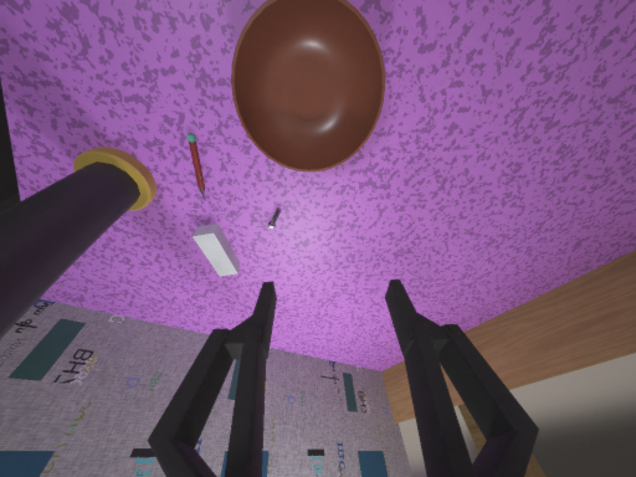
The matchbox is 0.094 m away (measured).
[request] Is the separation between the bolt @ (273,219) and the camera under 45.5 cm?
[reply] Yes.
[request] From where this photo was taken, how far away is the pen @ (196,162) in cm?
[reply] 30.2 cm.
